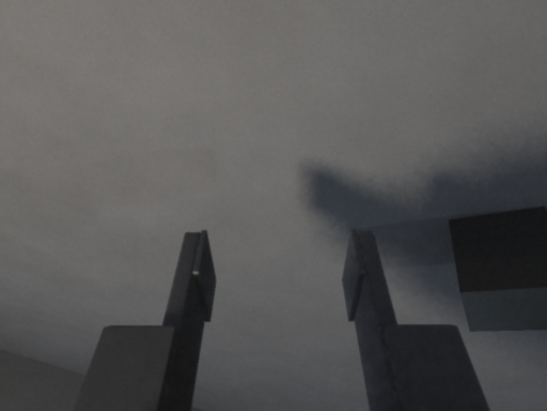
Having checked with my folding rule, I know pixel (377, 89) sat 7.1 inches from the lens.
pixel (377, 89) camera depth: 7.1 inches
